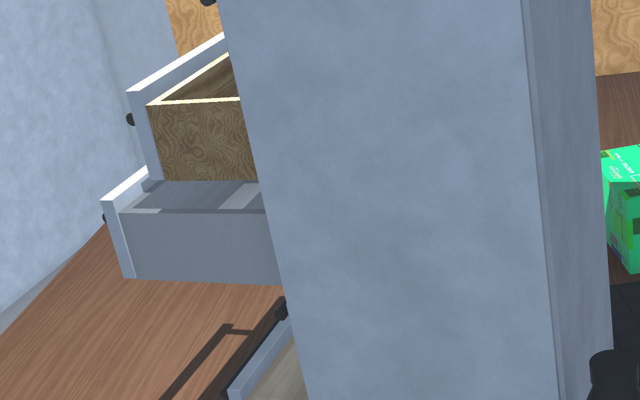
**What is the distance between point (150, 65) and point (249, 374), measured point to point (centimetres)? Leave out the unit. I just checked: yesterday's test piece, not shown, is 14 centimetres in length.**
320.1

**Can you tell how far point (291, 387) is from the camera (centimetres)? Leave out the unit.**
82.3

